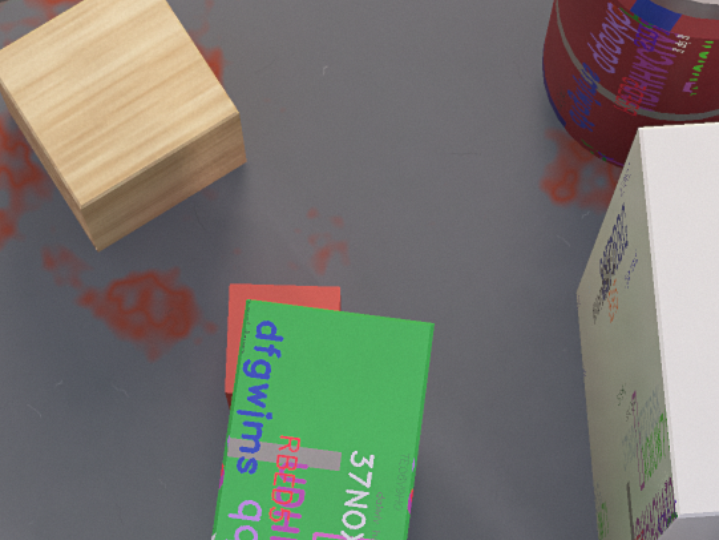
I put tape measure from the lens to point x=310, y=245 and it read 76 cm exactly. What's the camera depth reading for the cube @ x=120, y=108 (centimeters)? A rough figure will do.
The depth is 72 cm.
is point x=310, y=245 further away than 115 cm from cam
No.
